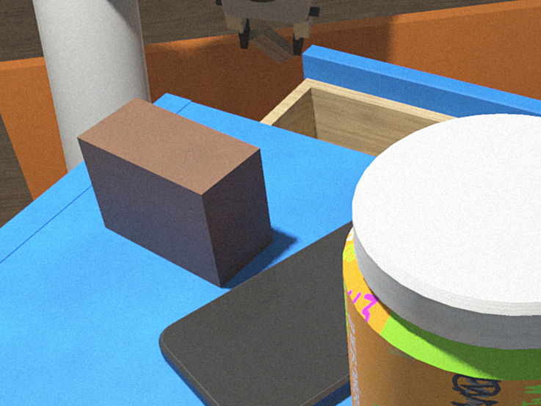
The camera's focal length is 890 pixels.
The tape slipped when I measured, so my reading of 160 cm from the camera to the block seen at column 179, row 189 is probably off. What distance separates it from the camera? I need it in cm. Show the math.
True size ~ 9.3 cm
Edge pixels: (81, 134), (272, 235)
Size in pixels = sqrt((272 - 81)**2 + (235 - 134)**2) = 216 px
Distance from the camera = focal length * true size / size in pixels = 890 * 9.3 / 216 = 38.3 cm
